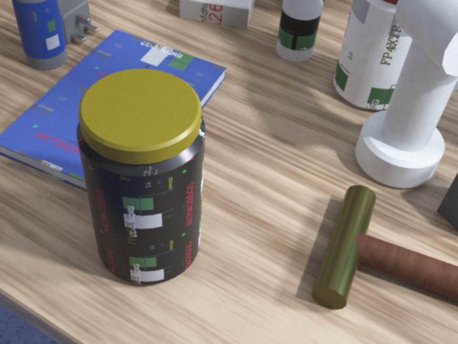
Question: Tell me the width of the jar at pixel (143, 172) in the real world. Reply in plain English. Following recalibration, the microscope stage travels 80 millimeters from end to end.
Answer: Approximately 79 millimeters.

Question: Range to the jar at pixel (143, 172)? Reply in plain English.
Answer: About 344 millimeters.

